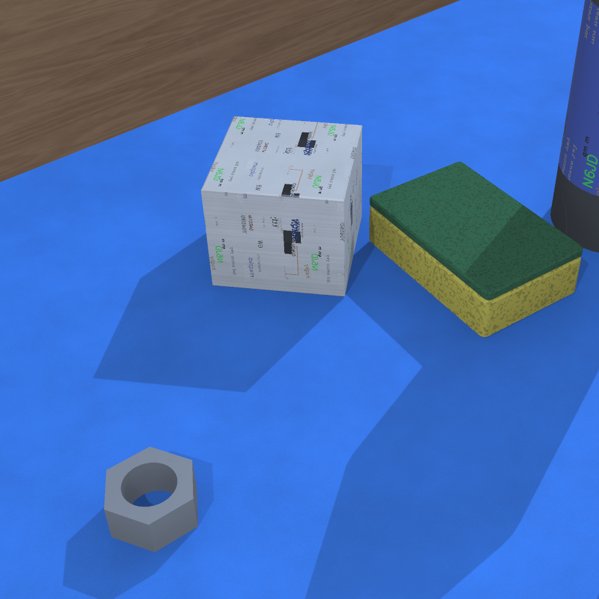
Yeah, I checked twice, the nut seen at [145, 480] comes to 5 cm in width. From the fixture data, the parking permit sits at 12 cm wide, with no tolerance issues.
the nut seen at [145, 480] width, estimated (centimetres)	5
